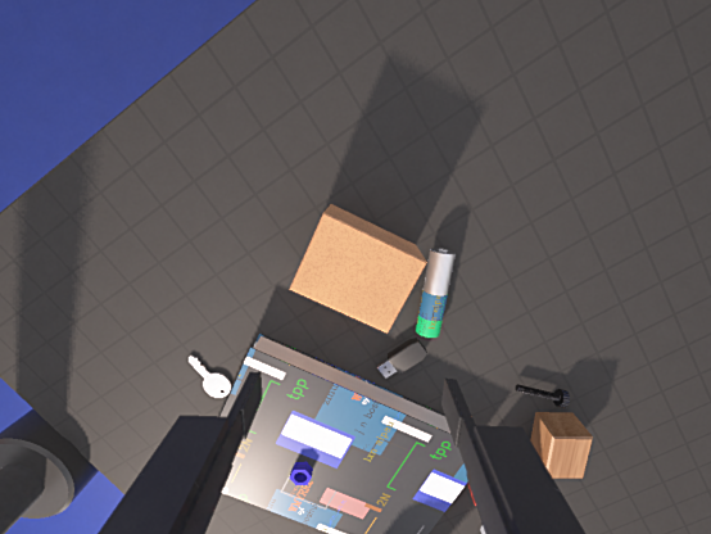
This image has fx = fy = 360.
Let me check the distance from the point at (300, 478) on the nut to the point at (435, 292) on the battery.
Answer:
0.191 meters
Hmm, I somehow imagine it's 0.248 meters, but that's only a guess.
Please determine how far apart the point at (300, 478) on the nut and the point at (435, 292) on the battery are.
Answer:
0.191 meters
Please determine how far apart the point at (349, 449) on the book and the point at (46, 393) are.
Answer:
0.267 meters
